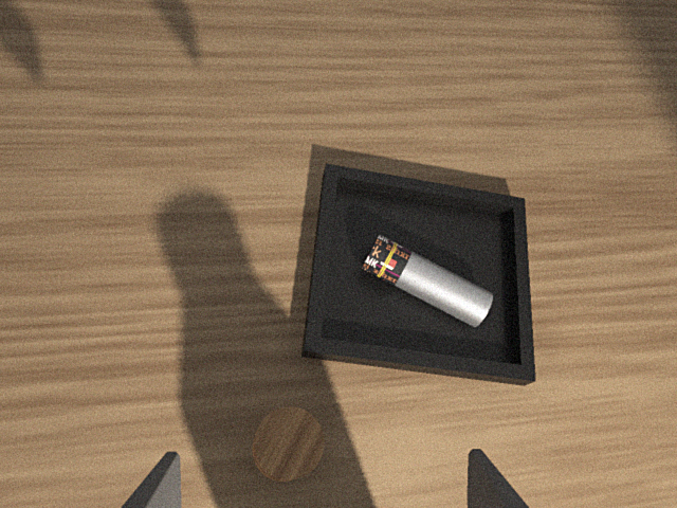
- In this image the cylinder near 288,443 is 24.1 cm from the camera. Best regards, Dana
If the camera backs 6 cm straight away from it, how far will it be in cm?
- 30.1 cm
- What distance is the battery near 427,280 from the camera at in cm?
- 29.2 cm
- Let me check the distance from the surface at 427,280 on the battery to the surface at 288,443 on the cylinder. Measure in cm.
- 11 cm
